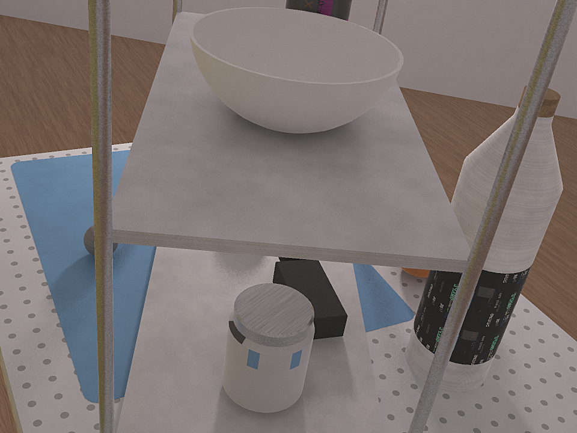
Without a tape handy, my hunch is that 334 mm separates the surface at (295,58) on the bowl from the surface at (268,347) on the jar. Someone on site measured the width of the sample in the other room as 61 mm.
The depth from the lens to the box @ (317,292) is 735 mm.
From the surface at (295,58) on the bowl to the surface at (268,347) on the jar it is 270 mm.
